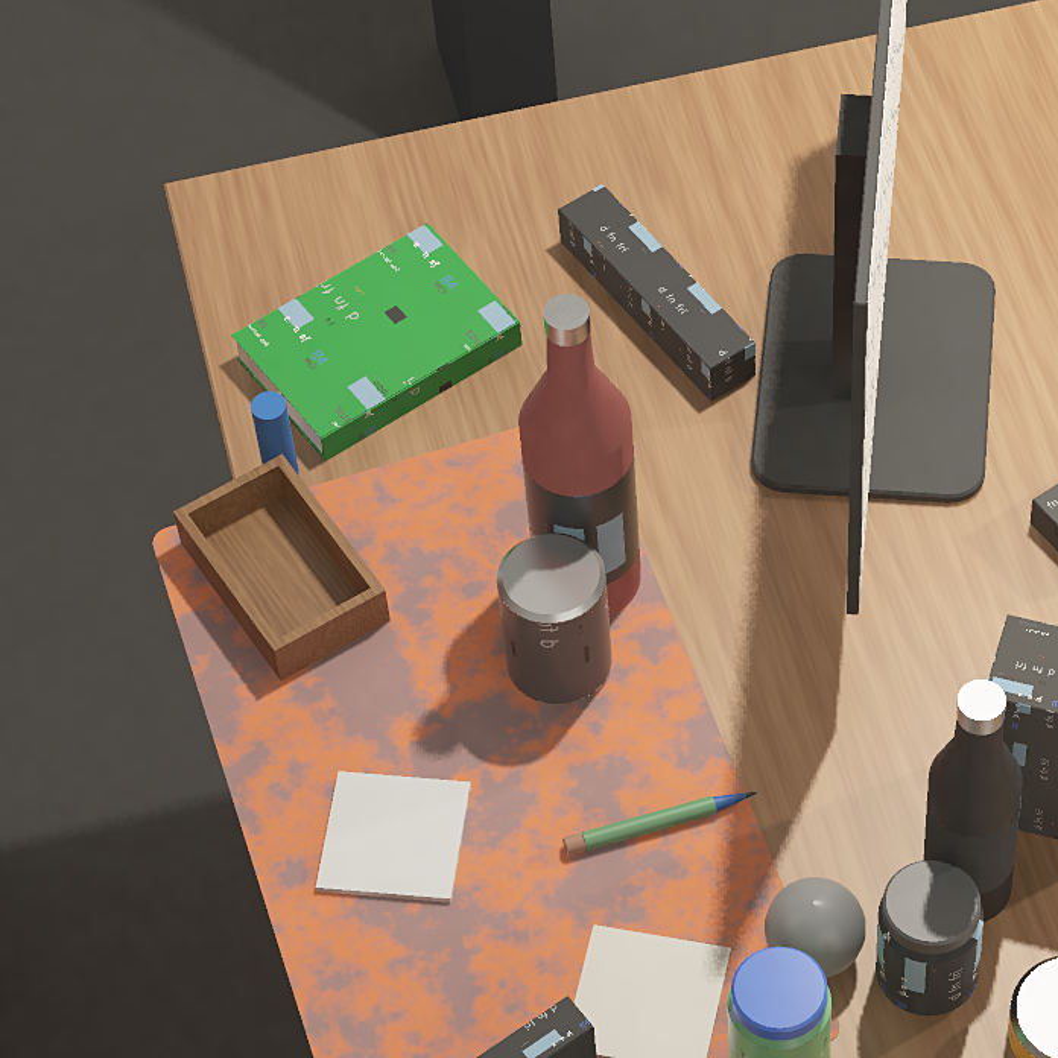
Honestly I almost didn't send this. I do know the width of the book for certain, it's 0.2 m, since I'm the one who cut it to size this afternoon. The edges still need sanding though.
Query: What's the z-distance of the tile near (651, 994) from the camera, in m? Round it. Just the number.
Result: 2.7
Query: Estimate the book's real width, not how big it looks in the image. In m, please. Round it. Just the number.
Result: 0.2
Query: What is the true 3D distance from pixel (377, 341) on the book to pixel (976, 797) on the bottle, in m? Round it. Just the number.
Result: 0.7
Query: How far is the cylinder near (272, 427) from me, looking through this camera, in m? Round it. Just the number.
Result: 2.9
